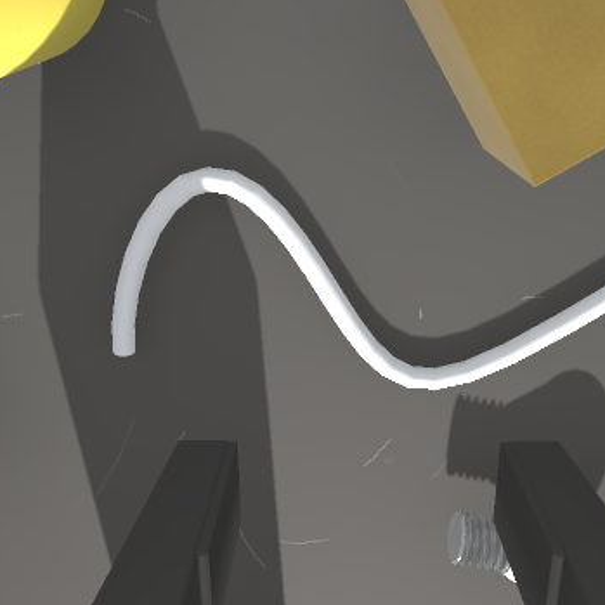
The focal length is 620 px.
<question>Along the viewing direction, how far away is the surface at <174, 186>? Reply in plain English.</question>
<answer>That's 17.4 cm.</answer>
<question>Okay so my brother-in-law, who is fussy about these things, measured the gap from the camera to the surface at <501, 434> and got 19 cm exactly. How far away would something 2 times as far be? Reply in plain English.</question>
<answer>It works out to 38 cm.</answer>
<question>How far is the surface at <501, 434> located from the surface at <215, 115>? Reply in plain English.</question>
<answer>It comes to 12.6 cm.</answer>
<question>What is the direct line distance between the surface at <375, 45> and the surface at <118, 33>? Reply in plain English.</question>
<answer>Straight line: 6.3 cm.</answer>
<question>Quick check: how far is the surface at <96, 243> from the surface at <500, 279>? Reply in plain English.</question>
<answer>11.3 cm</answer>
